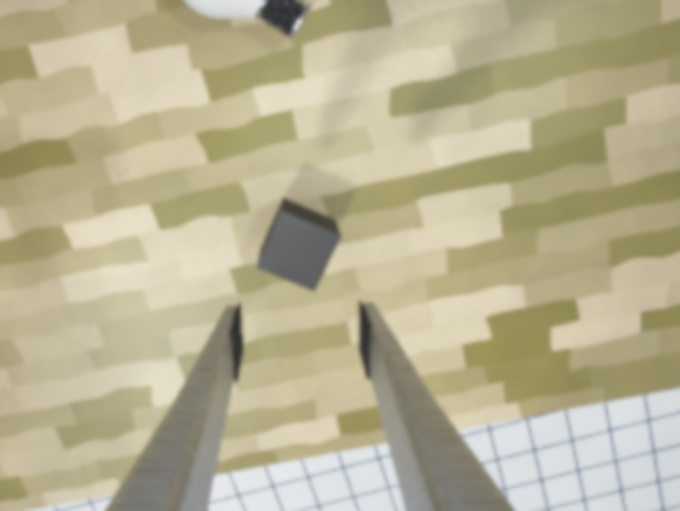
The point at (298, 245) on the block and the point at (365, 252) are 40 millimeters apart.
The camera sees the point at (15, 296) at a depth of 199 millimeters.
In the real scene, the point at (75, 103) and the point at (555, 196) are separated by 201 millimeters, point to point.
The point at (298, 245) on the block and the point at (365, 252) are 40 millimeters apart.
